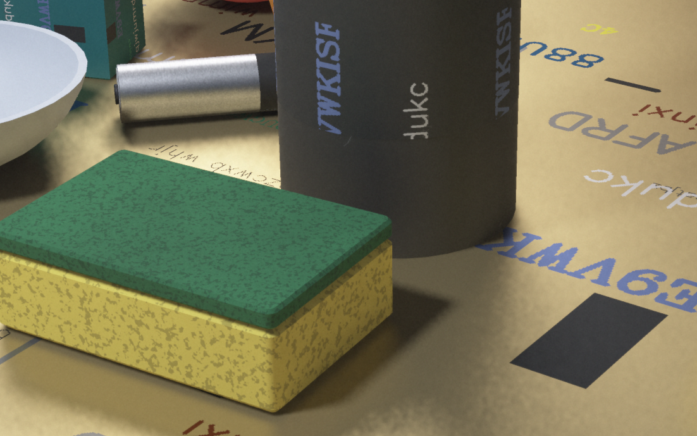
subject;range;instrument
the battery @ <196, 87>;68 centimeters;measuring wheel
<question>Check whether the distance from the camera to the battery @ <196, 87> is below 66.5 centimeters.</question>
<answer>no</answer>
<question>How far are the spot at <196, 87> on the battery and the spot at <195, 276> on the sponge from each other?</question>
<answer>From the spot at <196, 87> on the battery to the spot at <195, 276> on the sponge it is 18 centimeters.</answer>
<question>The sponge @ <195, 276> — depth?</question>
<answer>The distance from the camera to the sponge @ <195, 276> is 51.2 centimeters.</answer>
